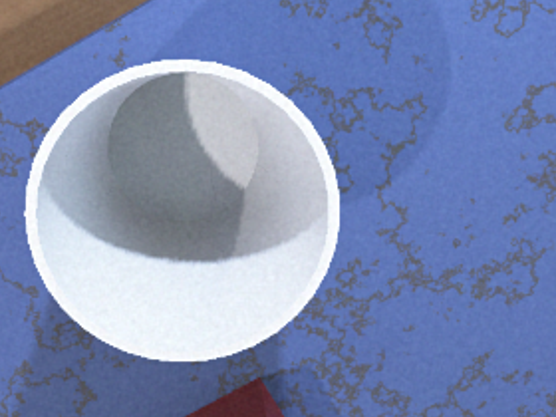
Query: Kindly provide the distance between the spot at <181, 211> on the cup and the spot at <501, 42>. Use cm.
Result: 13.3 cm
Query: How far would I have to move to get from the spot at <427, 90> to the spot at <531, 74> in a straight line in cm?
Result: 3.8 cm
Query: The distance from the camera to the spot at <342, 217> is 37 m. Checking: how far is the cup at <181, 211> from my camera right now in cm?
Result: 36.3 cm
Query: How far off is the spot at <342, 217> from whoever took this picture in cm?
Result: That 37 m doesn't fit this picture. I'd estimate 37.4 cm.
